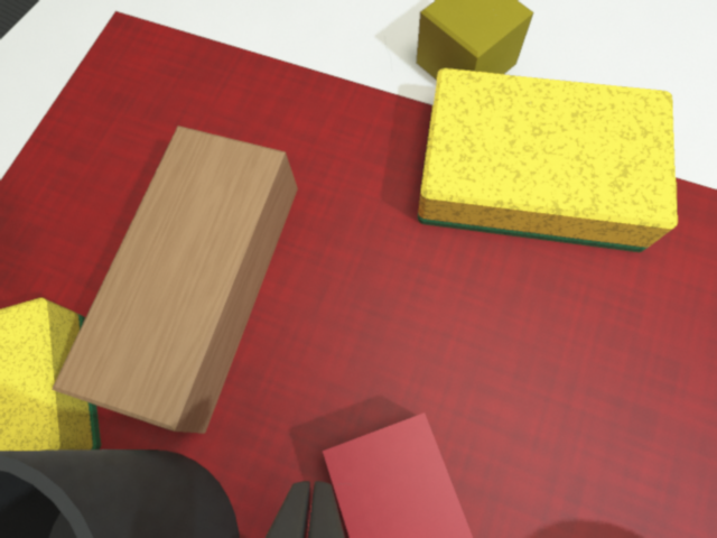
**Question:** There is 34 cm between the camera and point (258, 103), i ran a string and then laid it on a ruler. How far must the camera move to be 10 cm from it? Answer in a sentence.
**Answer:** That would be 24 cm.

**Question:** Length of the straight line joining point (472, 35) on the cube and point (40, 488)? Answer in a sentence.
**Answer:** Measured in 3D, the distance from point (472, 35) on the cube to point (40, 488) is 28.8 cm.

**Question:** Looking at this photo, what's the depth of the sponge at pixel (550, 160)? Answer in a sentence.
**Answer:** The distance from the camera to the sponge at pixel (550, 160) is 27.3 cm.

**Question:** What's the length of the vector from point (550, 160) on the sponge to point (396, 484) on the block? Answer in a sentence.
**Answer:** A string stretched from point (550, 160) on the sponge to point (396, 484) on the block would measure 18.1 cm.

